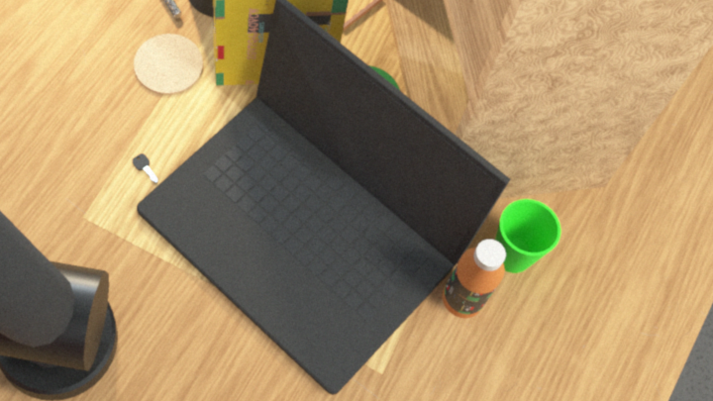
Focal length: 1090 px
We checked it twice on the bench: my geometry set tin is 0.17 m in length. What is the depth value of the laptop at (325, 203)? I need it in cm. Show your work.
Physical size: about 31.9 cm
Endpoints: (222, 128), (429, 294)
Size in pixels = sqrt((429 - 222)^2 + (294 - 128)^2) = 265 px
Distance = focal length * physical size / size in pixels = 1090 * 31.9 / 265 = 131.2 cm
